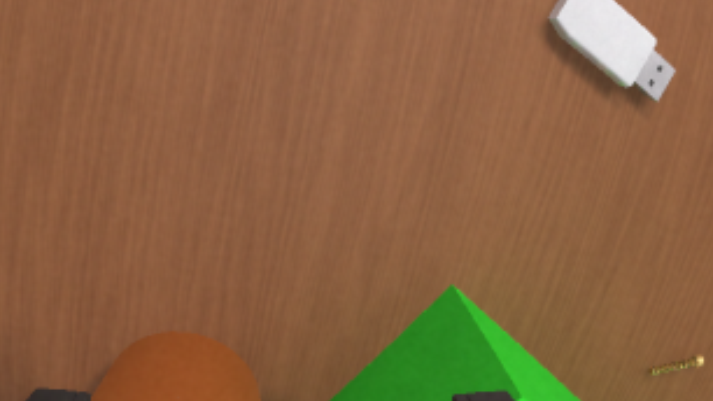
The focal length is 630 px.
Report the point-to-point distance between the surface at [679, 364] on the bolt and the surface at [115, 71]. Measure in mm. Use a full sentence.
The Euclidean distance from the surface at [679, 364] on the bolt to the surface at [115, 71] measures 220 millimeters.
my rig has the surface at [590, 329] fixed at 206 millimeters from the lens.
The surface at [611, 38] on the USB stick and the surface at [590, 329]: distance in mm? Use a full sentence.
The straight-line distance between the surface at [611, 38] on the USB stick and the surface at [590, 329] is 99 millimeters.
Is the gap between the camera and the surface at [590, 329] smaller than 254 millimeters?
yes
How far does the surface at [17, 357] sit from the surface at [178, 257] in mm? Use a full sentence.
Measured point to point, the surface at [178, 257] and the surface at [17, 357] are 68 millimeters apart.
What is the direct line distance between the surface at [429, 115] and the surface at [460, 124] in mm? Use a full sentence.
A straight line from the surface at [429, 115] to the surface at [460, 124] would be 9 millimeters long.
